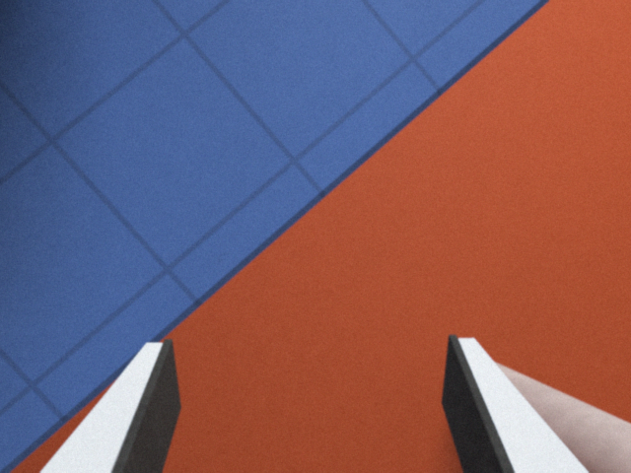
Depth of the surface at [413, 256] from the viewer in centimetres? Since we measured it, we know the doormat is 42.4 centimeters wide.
The depth of the surface at [413, 256] is 85.6 centimeters.
